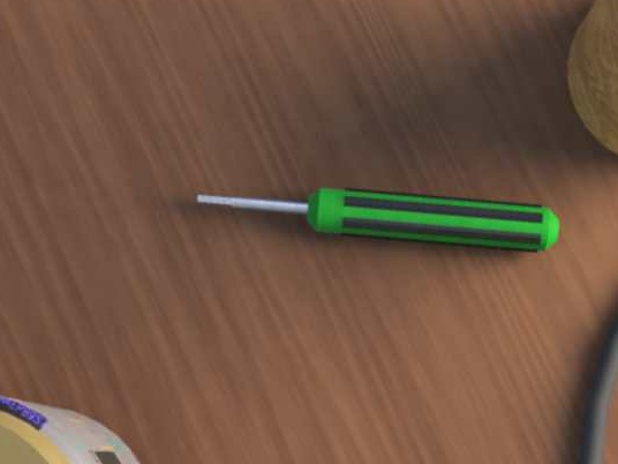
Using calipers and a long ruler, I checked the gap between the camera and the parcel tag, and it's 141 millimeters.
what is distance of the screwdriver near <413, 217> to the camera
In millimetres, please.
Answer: 465 millimeters, roughly.
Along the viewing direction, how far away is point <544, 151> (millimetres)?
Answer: Approximately 481 millimeters.
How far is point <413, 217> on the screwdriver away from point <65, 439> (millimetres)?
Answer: Approximately 147 millimeters.
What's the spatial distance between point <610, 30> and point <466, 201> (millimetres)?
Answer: Around 72 millimeters.
